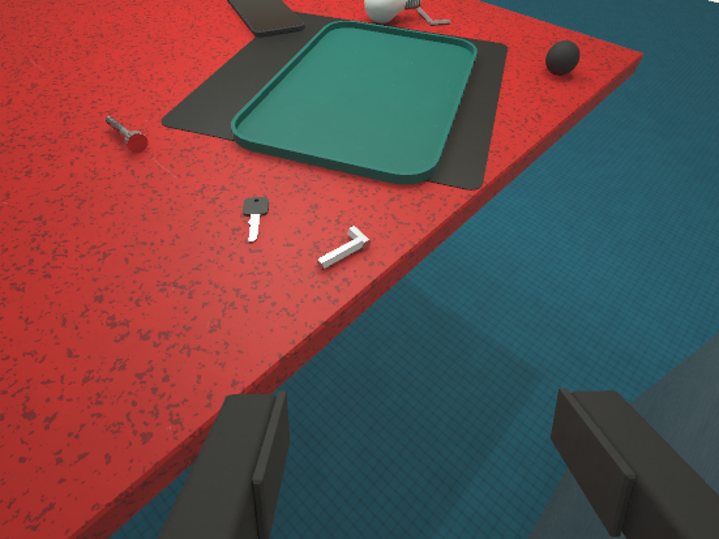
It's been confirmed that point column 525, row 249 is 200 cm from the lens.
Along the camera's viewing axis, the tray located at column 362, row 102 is 57.6 cm out.
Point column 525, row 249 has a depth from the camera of 200 cm.
